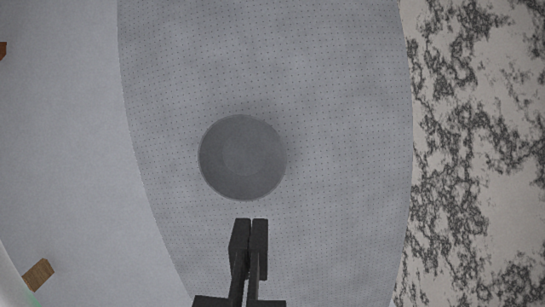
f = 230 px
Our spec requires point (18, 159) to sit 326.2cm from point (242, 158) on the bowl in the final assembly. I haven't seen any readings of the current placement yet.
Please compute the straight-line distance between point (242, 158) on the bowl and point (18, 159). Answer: Around 235.9cm
